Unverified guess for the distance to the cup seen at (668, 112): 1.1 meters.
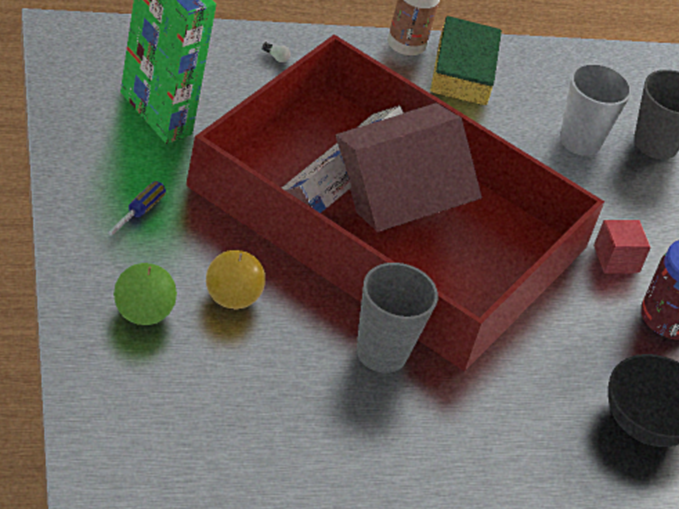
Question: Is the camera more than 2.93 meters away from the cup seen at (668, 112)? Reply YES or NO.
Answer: NO.

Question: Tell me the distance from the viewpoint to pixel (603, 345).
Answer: 2.1 meters.

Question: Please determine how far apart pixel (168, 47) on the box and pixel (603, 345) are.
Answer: 0.57 meters.

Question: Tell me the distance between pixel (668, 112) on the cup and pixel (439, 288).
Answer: 0.38 meters.

